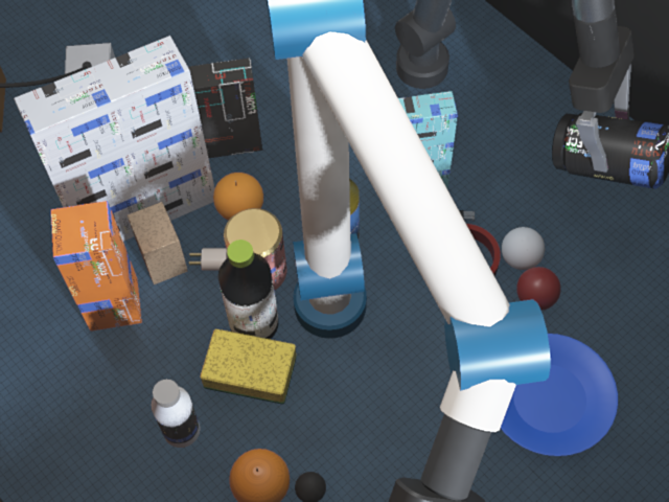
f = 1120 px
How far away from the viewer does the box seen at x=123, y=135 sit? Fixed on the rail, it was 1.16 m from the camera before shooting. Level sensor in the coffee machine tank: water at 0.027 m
1.16 m, as you mentioned.
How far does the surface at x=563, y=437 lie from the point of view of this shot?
The depth is 1.19 m.
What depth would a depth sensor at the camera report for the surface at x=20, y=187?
That's 1.36 m.
